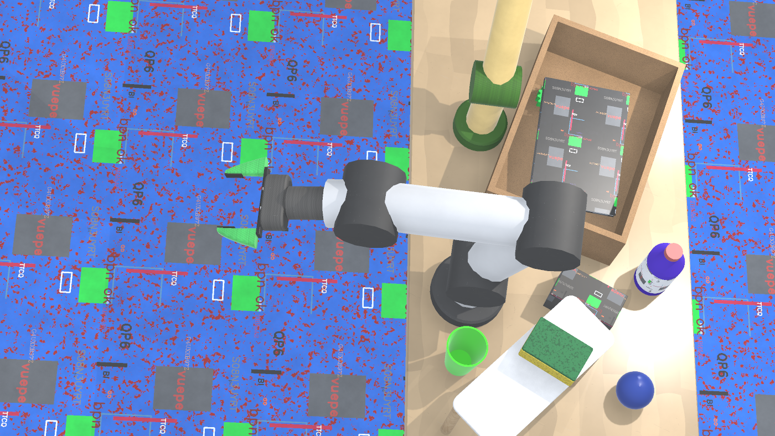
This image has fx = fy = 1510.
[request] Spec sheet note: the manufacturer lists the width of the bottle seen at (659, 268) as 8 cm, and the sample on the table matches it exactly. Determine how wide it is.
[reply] 8 cm
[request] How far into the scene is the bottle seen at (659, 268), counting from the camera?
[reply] 338 cm
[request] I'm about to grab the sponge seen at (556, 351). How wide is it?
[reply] 12 cm
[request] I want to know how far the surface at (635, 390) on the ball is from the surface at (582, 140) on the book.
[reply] 60 cm
